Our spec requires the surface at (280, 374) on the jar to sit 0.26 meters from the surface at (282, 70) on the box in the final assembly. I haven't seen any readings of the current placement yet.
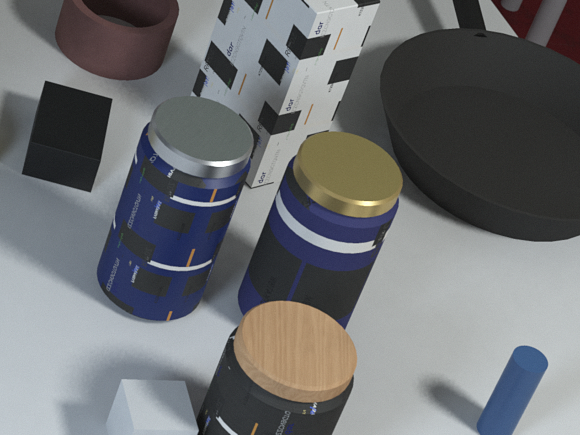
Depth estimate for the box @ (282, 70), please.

1.68 meters

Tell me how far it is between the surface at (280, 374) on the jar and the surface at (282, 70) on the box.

0.33 meters

